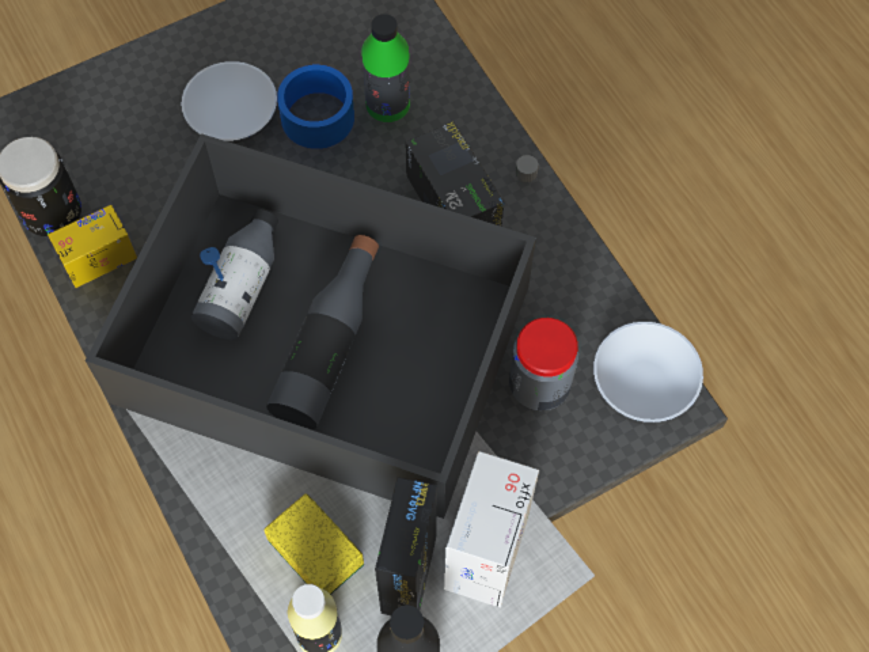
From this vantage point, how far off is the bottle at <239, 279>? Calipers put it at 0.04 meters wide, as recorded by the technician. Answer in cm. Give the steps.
True size: about 4.0 cm, as given
Endpoints: (217, 262), (263, 284)
Size in pixels = sqrt((263 - 217)^2 + (284 - 262)^2) = 51 px
Focal length: about 1330 px
Distance = focal length * true size / size in pixels = 1330 * 4.0 / 51 = 104.3 cm
